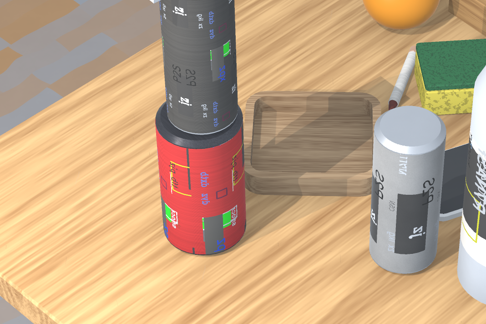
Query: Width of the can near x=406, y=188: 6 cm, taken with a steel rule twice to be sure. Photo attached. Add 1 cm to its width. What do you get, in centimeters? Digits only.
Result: 7
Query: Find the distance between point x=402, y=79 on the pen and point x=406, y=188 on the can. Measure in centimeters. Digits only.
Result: 28
